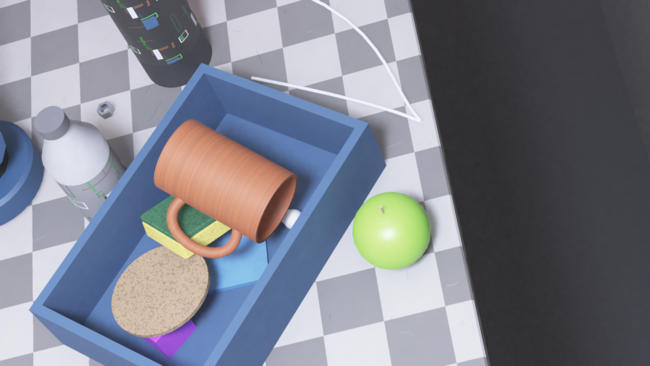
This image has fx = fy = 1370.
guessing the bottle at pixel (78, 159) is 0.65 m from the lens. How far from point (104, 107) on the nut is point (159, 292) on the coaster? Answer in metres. 0.28 m
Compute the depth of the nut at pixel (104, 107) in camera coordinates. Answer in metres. 1.48 m
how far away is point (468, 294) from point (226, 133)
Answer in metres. 0.32 m
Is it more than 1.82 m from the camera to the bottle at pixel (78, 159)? Nope
